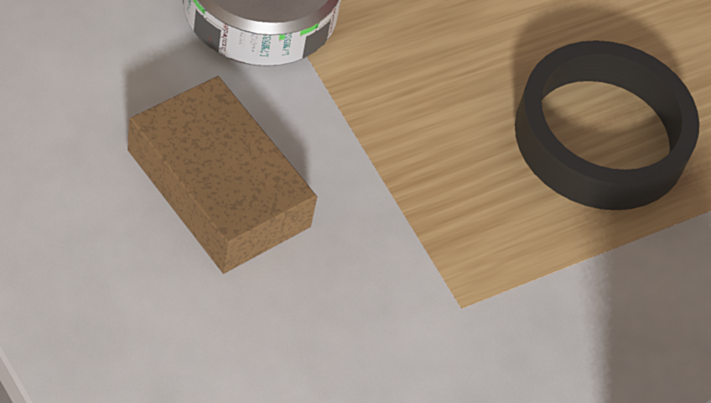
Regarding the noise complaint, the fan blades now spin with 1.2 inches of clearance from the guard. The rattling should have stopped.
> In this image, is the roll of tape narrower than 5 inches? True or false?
true
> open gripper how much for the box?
2.3 inches
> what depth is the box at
35 inches
